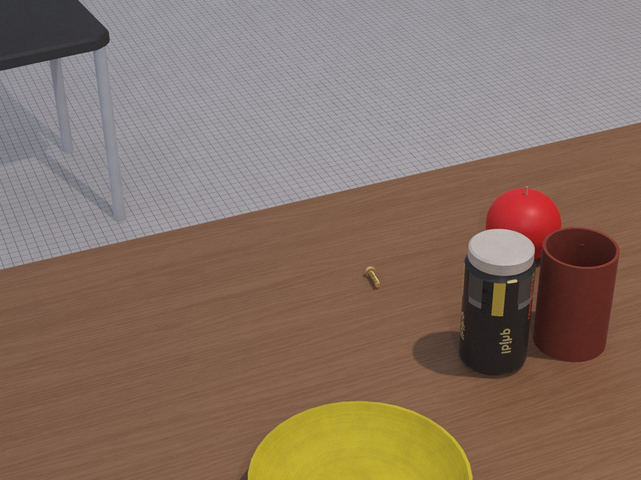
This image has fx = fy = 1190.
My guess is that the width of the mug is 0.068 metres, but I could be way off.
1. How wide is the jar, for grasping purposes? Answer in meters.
0.065
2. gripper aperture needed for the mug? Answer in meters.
0.071
